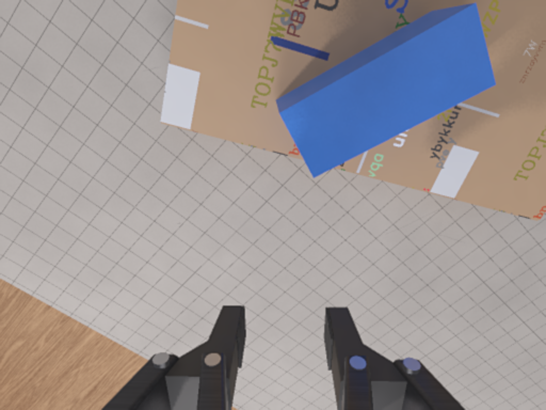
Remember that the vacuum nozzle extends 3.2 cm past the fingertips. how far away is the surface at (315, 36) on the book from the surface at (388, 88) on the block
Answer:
Just about 4.5 cm.
